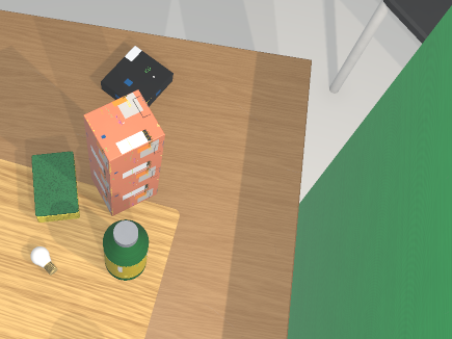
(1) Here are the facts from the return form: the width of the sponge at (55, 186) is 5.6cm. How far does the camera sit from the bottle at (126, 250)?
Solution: 76cm
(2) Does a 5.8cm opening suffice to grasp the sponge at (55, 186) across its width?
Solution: yes
